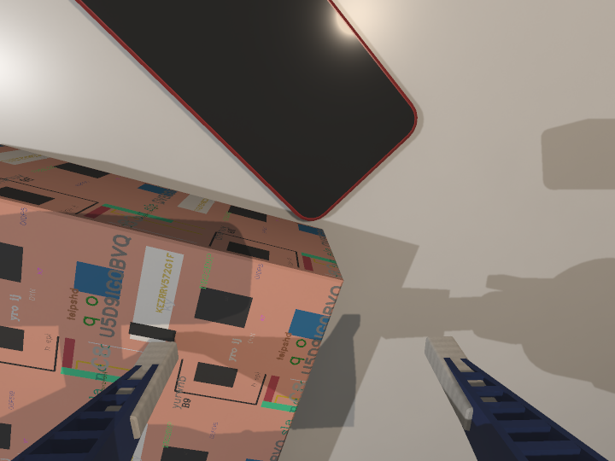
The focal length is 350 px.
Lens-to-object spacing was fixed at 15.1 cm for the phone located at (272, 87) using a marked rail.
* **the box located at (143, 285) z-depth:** 12 cm
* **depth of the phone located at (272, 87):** 15.1 cm
